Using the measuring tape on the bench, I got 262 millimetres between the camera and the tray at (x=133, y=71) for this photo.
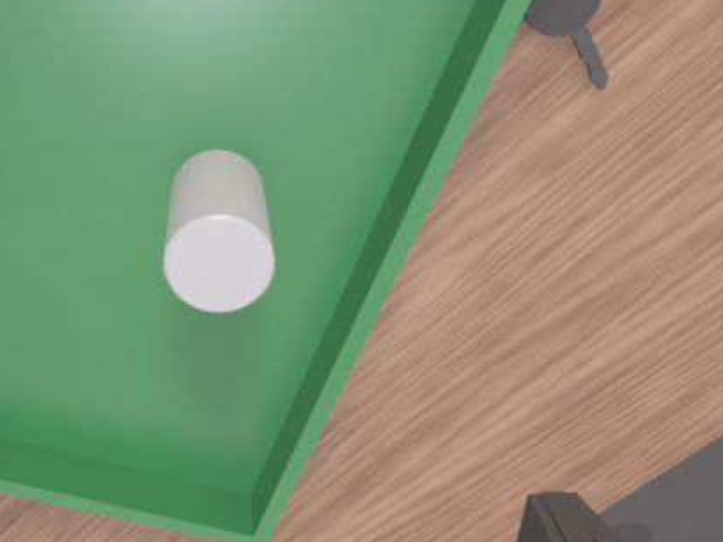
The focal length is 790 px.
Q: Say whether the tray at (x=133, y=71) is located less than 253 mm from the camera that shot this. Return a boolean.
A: False
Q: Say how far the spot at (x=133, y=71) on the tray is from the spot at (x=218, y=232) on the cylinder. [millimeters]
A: The segment joining the spot at (x=133, y=71) on the tray and the spot at (x=218, y=232) on the cylinder has a length of 73 mm.
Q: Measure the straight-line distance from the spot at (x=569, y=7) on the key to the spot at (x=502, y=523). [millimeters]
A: The vector from the spot at (x=569, y=7) on the key to the spot at (x=502, y=523) has a length of 241 mm.
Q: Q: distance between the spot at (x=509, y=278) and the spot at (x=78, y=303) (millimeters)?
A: Taking depth into account, the spot at (x=509, y=278) and the spot at (x=78, y=303) are 172 mm apart.
